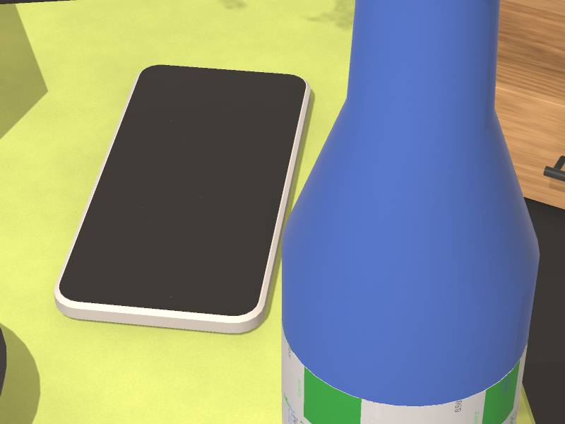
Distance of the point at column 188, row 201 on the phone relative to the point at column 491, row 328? Looks like 254 mm.
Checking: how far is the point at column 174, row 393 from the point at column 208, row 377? About 14 mm, straight-line.
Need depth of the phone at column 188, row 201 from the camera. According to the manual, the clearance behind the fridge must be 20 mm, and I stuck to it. The camera is 560 mm from the phone at column 188, row 201.
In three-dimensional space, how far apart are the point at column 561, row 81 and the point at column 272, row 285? It's about 1354 mm.
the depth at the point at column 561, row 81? Its depth is about 1827 mm.
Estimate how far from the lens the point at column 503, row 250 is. Somewhere near 317 mm.
